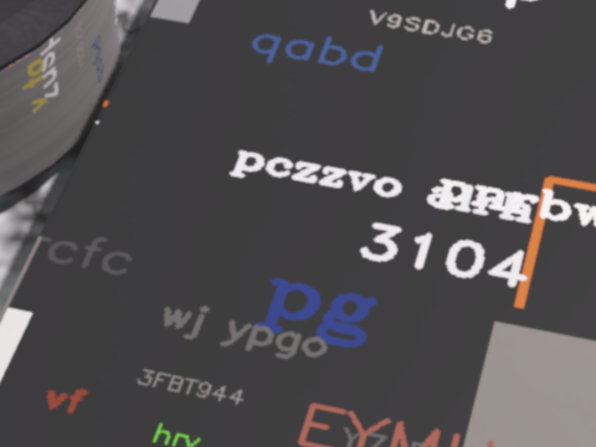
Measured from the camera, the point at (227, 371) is 0.274 metres away.
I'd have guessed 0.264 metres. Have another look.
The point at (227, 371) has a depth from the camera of 0.274 metres.
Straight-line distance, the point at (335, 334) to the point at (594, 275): 0.039 metres.
